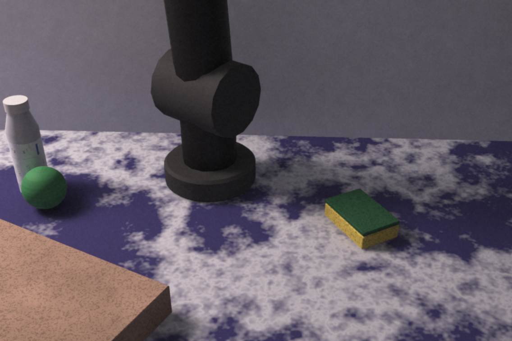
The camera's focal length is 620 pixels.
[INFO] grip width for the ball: 0.055 metres
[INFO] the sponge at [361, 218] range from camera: 0.778 metres
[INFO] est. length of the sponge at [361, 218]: 0.091 metres
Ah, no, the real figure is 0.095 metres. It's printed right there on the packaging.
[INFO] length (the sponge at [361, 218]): 0.095 metres
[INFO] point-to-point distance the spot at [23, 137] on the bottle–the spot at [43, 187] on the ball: 0.078 metres
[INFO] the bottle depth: 0.84 metres
